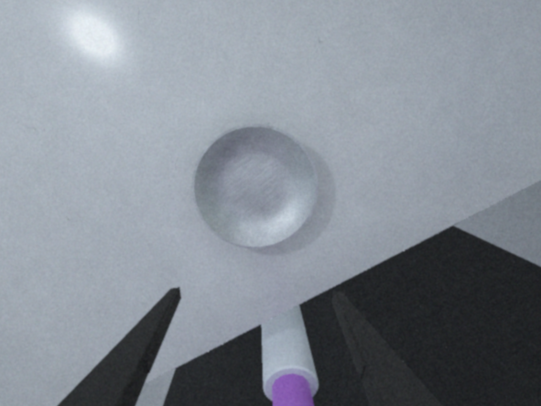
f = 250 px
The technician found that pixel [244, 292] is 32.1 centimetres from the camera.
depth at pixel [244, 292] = 32.1 centimetres
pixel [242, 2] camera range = 24.2 centimetres
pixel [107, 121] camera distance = 26 centimetres
